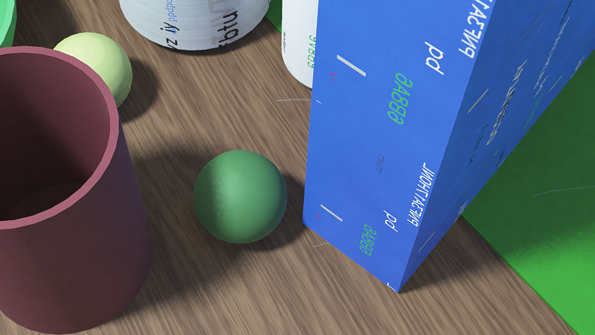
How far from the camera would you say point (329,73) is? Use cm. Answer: 29.3
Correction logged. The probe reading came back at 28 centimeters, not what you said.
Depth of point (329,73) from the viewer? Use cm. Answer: 28
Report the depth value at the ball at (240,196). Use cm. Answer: 34.9
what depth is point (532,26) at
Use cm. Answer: 26.5
